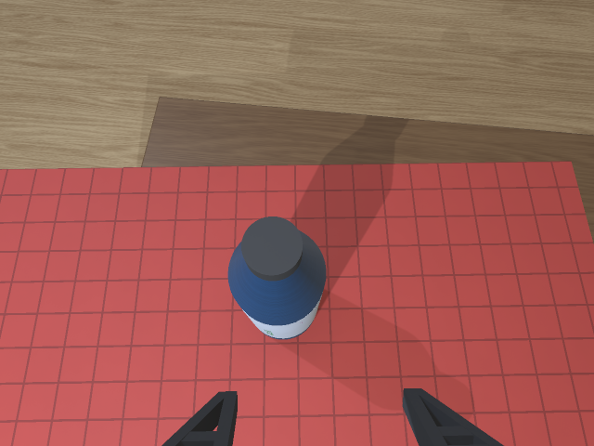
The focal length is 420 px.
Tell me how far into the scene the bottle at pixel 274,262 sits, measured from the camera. 20.1cm
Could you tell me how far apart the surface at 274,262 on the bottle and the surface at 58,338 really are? 27.4cm
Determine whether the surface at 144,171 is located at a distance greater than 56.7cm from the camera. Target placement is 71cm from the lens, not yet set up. no
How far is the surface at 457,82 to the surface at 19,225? 120cm
